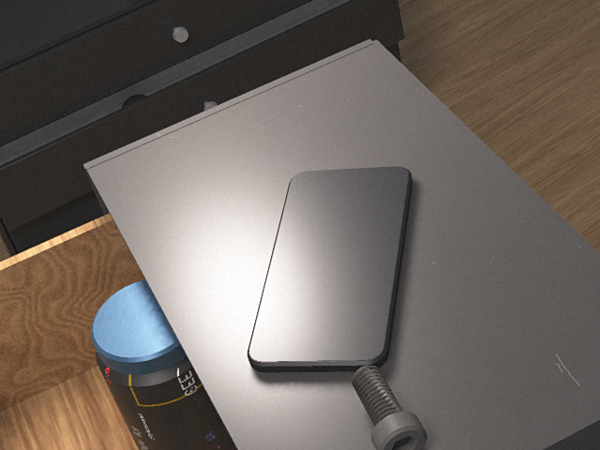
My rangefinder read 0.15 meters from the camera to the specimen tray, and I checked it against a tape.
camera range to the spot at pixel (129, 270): 0.85 meters
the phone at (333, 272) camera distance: 0.67 meters
